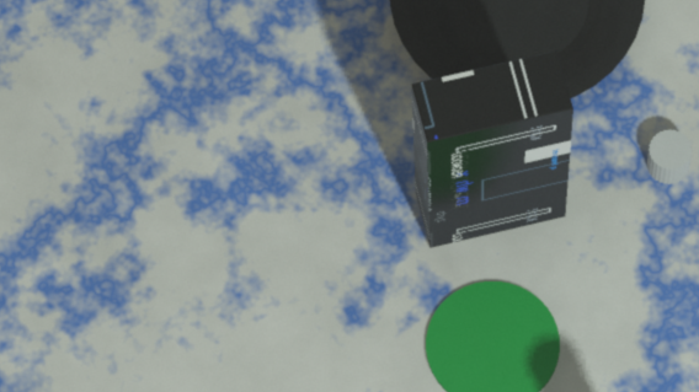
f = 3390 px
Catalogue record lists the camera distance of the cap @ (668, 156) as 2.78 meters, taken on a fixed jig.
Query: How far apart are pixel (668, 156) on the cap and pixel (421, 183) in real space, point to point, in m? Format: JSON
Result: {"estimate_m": 0.21}
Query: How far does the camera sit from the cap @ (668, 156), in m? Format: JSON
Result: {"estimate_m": 2.78}
